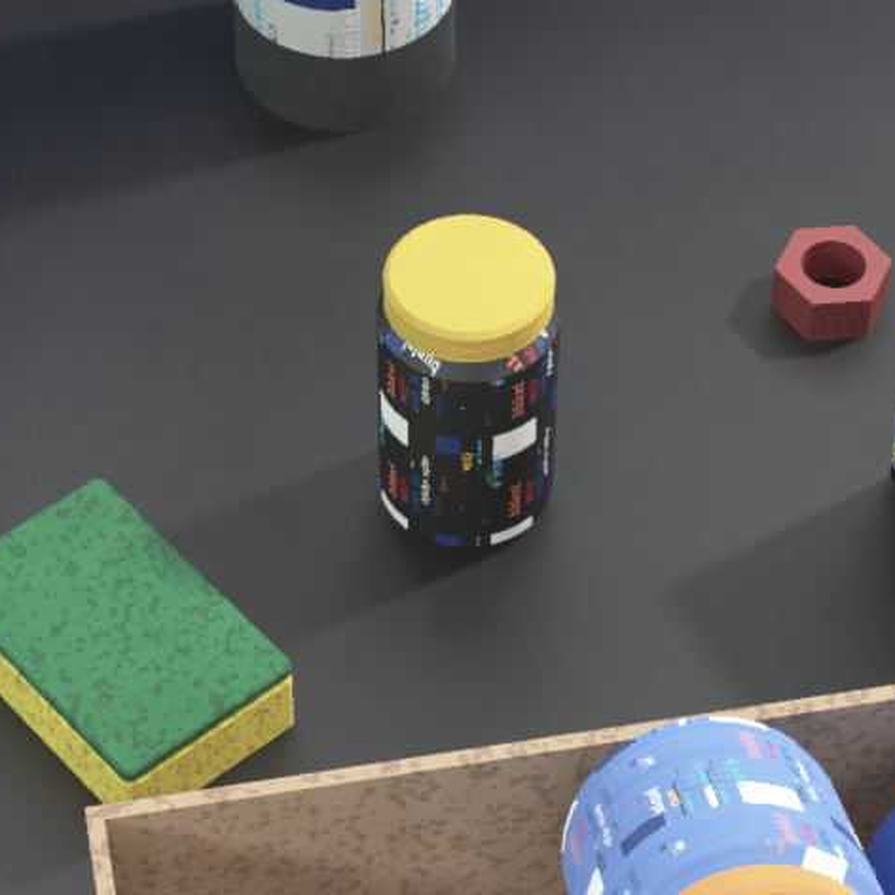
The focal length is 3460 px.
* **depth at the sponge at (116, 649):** 116 cm
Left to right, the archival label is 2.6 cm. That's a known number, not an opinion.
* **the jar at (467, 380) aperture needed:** 6 cm
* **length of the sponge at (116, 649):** 11 cm
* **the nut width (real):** 4 cm
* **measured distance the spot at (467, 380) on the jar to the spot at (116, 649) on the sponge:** 15 cm
